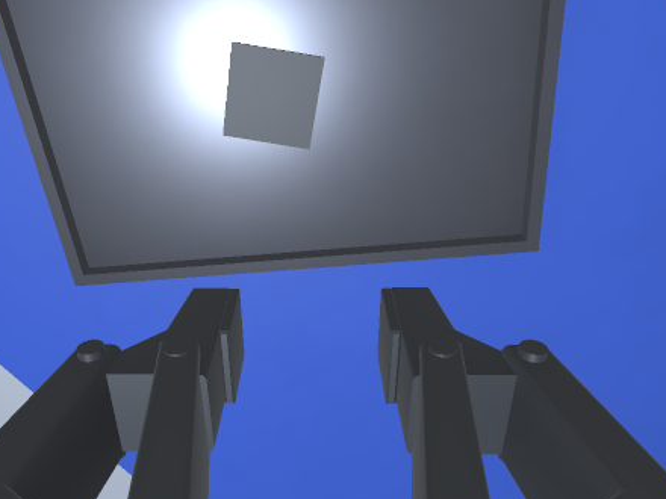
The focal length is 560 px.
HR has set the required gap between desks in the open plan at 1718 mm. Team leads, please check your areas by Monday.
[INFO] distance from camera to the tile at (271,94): 331 mm
